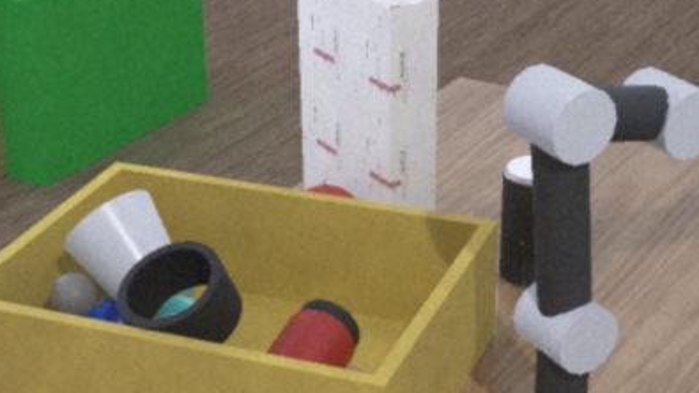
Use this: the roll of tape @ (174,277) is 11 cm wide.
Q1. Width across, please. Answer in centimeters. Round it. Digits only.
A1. 11

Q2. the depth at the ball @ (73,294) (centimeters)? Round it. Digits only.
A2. 141

